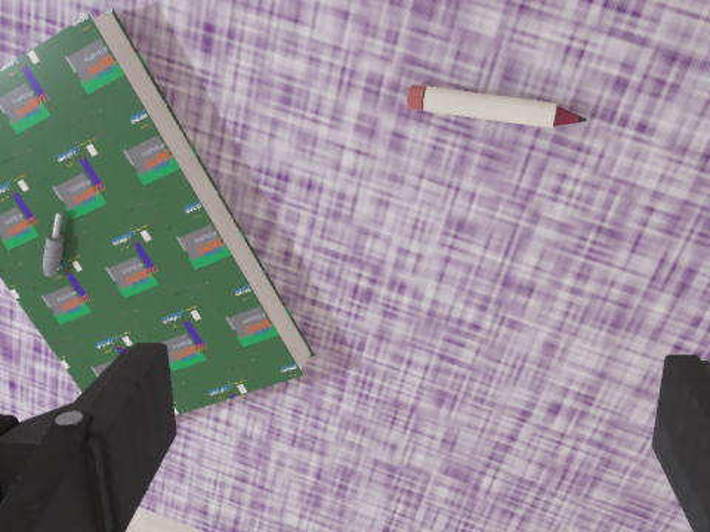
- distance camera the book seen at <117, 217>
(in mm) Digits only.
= 464
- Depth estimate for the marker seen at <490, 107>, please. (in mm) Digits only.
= 386
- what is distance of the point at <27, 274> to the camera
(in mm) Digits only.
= 502
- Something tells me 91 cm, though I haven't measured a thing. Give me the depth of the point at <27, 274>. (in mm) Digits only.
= 502
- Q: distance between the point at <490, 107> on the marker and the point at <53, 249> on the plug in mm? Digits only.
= 278
